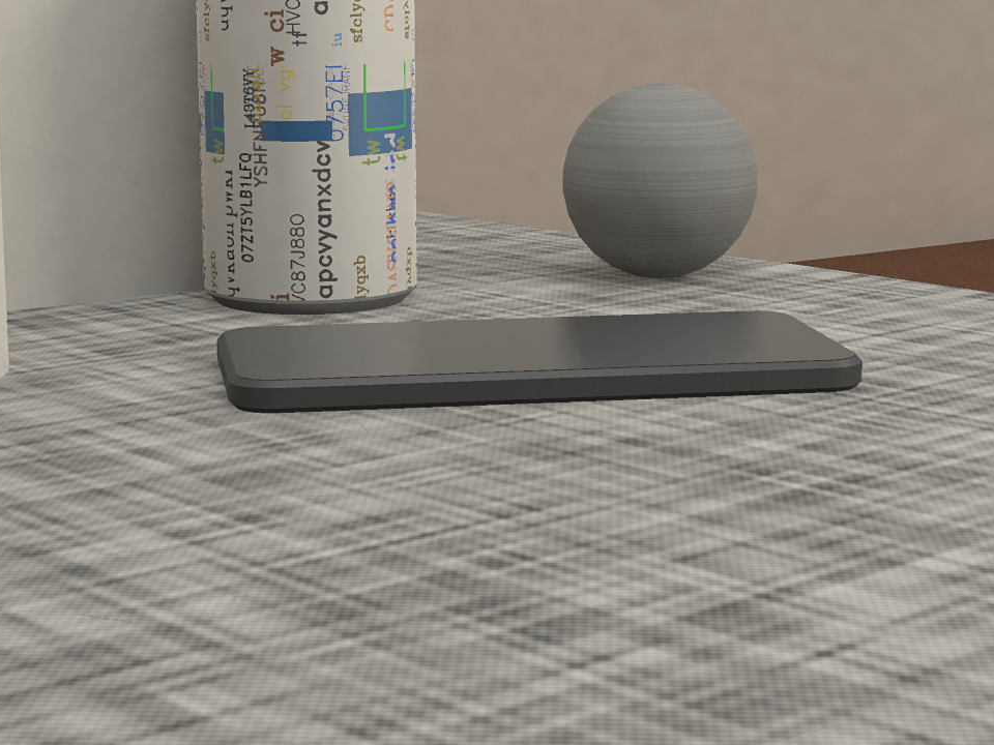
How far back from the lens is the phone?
The camera sees the phone at a depth of 22.8 inches.
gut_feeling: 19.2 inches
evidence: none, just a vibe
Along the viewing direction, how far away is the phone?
Along the camera's viewing axis, the phone is 22.8 inches out.
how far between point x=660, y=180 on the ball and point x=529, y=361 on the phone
Straight-line distance, point x=660, y=180 on the ball to point x=529, y=361 on the phone: 6.4 inches.
